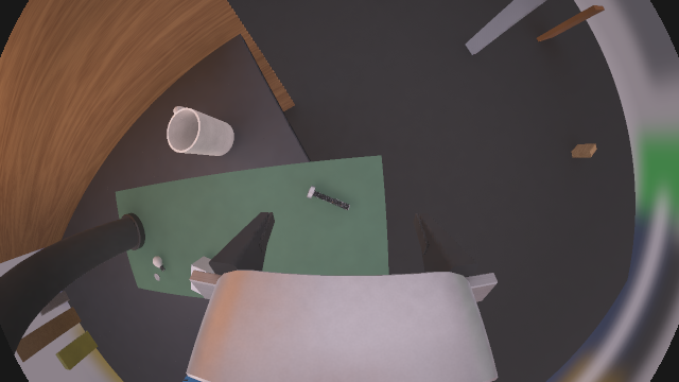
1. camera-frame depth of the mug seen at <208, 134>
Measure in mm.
287 millimetres
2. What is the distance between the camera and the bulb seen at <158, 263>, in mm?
378 millimetres
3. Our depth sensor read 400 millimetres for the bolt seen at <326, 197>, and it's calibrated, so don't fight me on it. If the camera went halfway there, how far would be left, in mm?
200 millimetres
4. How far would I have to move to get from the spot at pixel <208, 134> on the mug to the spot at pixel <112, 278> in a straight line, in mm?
662 millimetres
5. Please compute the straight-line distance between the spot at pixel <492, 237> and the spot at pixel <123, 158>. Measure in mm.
2025 millimetres
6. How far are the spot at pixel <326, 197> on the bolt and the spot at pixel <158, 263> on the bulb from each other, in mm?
443 millimetres
